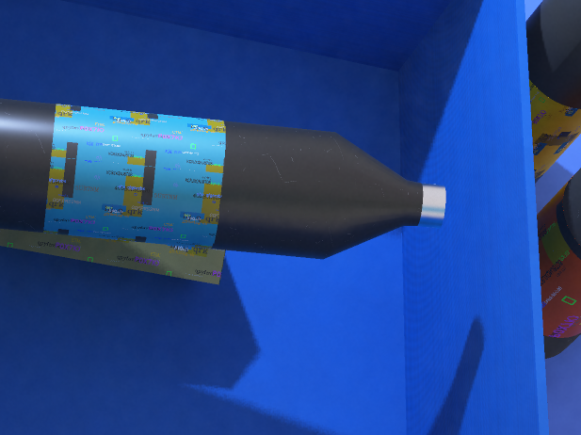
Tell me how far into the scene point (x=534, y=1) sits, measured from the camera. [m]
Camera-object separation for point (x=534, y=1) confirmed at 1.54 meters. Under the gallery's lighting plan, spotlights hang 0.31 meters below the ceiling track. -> 1.54 meters.
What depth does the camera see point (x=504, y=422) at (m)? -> 1.22 meters.
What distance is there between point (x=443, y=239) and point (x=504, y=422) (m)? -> 0.16 meters.
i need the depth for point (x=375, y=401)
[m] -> 1.35 meters.
